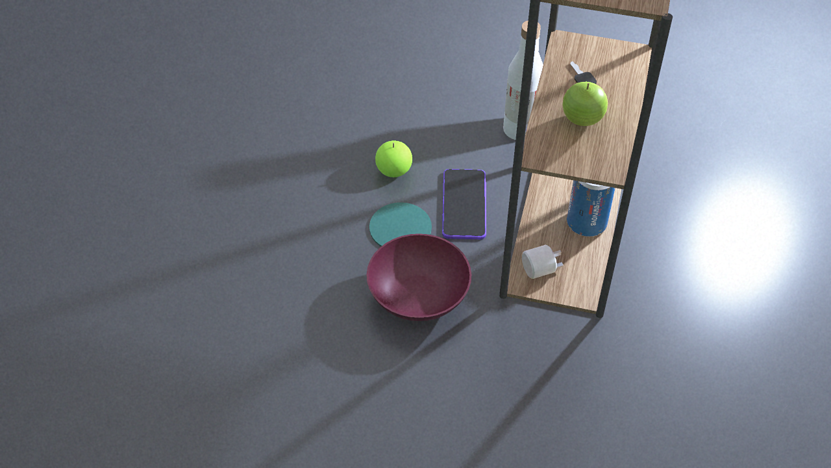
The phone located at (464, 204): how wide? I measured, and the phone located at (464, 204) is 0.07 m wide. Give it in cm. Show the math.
True size = 7.0 cm (your figure)
There's nothing to calculate: the width is 7.0 cm.
